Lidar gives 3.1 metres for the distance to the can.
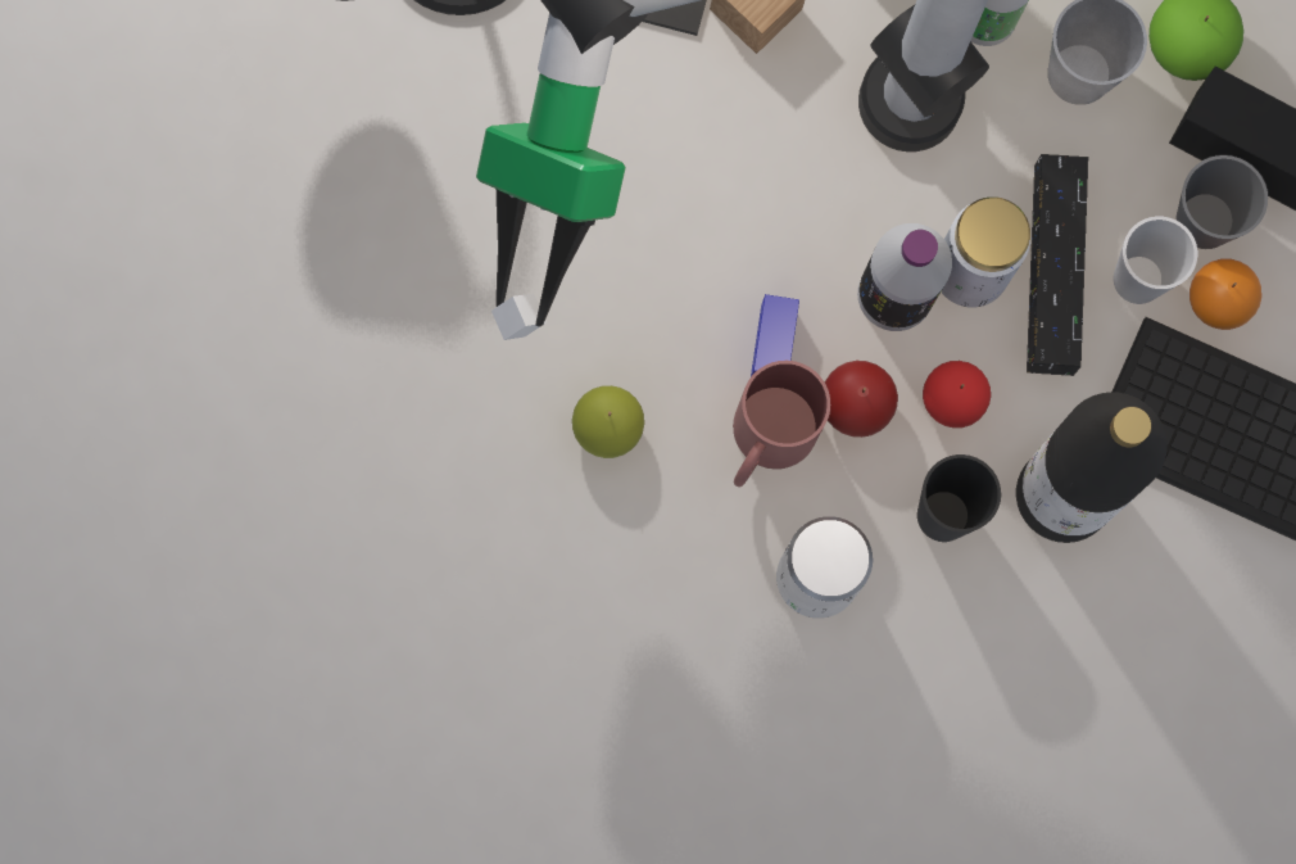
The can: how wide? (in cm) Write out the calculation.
Distance from the camera ≈ 310.0 cm (as stated)
Edges: (790, 542), (858, 592)
Apparent size = √((858 - 790)² + (592 - 542)²) = 84 px
Focal length ≈ 3350 px
Physical size = distance from the camera × apparent size / focal length = 310.0 × 84 / 3350 = 7.8 cm
